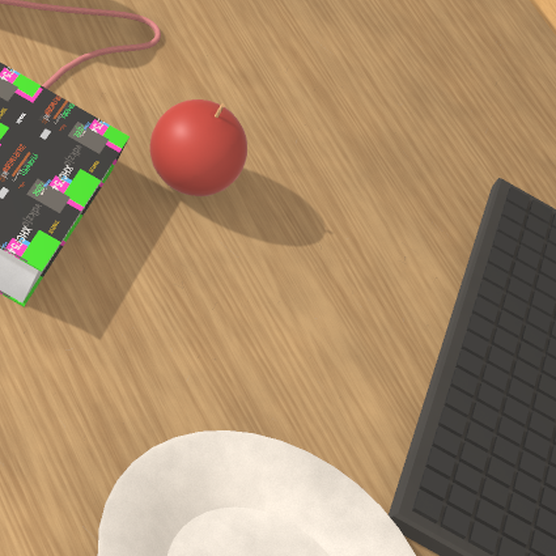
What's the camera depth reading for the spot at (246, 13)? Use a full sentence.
Along the camera's viewing axis, the spot at (246, 13) is 1.27 metres out.
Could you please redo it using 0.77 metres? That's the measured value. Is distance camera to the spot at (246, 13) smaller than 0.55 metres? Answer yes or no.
No.
